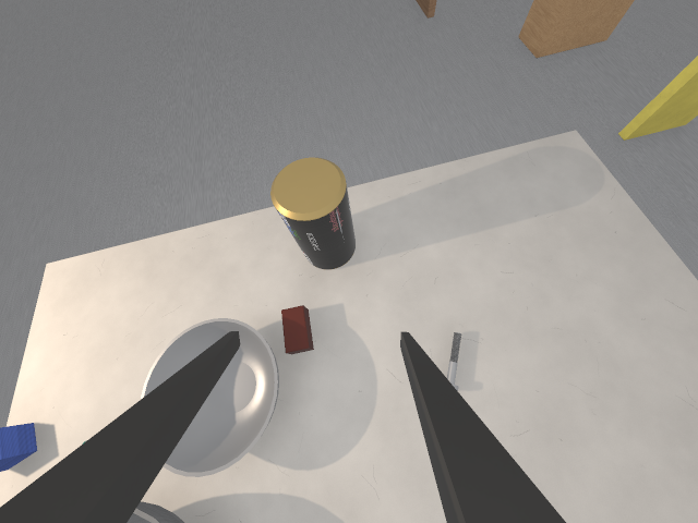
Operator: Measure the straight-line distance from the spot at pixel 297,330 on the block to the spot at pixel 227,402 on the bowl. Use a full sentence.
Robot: The spot at pixel 297,330 on the block and the spot at pixel 227,402 on the bowl are 0.103 m apart.
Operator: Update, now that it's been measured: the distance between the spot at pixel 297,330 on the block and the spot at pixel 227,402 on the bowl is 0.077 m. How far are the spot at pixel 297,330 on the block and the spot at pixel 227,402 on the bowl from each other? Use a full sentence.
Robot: Measured point to point, the spot at pixel 297,330 on the block and the spot at pixel 227,402 on the bowl are 0.077 m apart.
